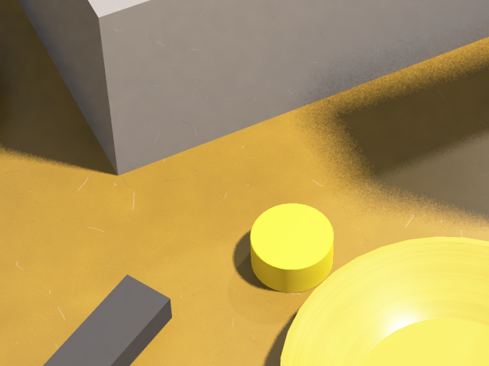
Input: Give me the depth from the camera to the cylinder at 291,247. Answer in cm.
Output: 88.1 cm
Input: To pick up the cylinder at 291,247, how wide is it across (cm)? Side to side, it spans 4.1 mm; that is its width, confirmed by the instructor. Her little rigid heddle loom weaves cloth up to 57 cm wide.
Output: That 4.1 mm doesn't fit this picture. I'd estimate 4.1 cm.
